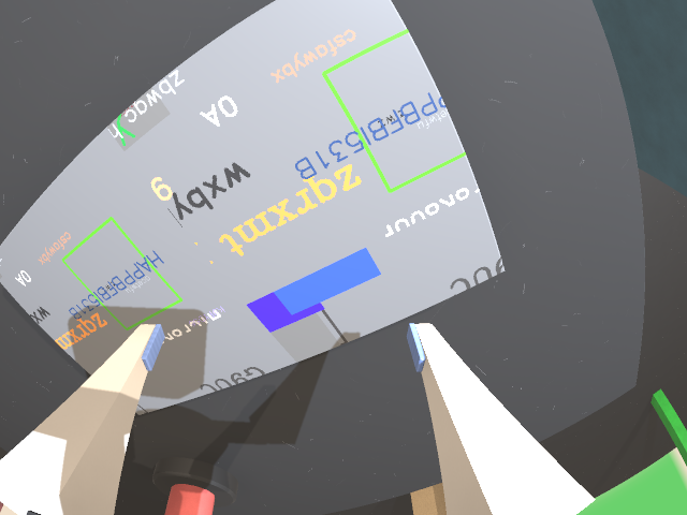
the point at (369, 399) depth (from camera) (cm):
25
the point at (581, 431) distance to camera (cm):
171
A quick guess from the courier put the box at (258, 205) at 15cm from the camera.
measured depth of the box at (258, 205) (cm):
14
